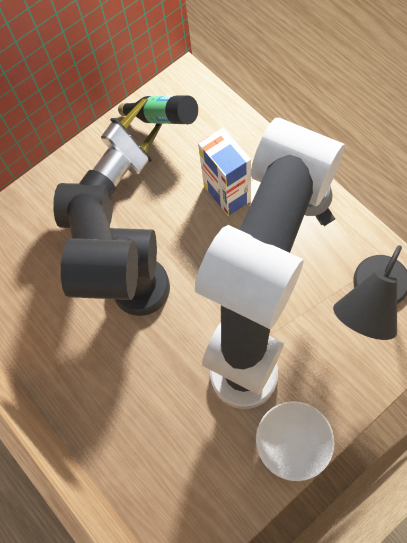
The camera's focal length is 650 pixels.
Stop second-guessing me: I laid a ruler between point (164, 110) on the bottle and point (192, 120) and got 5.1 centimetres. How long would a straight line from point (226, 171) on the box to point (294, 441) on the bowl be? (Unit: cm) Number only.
43.6
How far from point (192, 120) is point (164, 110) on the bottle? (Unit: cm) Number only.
5.1
